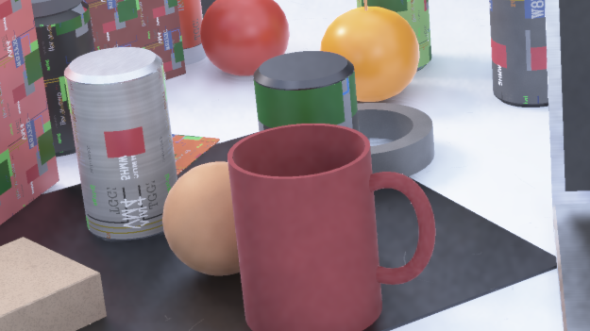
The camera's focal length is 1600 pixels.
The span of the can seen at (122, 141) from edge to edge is 64 mm.
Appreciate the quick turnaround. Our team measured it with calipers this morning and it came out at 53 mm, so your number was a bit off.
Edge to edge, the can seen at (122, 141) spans 53 mm.
